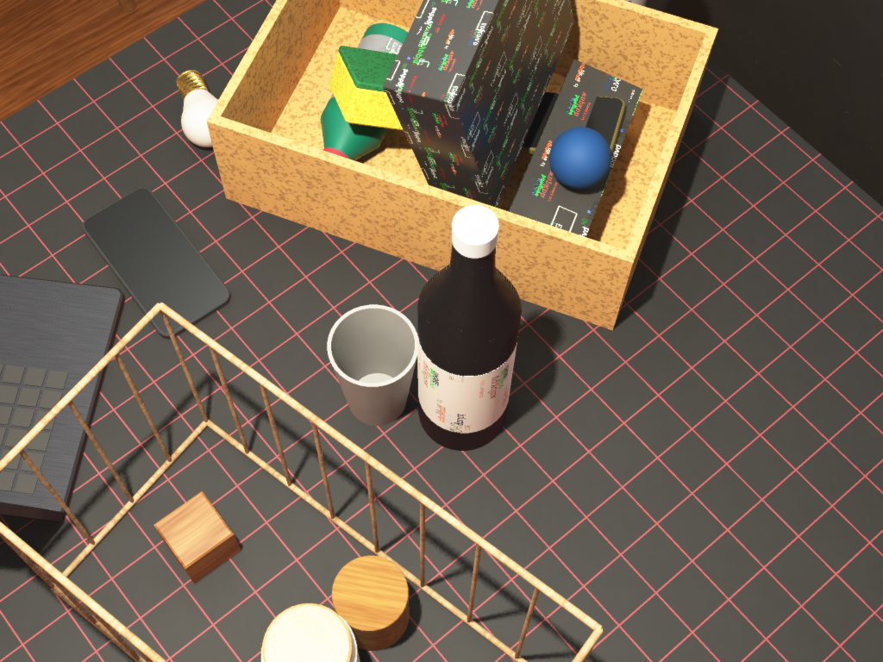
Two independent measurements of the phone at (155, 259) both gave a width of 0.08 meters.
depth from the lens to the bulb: 1.29 meters
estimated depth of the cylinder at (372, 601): 1.03 meters
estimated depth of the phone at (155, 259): 1.25 meters
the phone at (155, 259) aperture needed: 0.08 meters
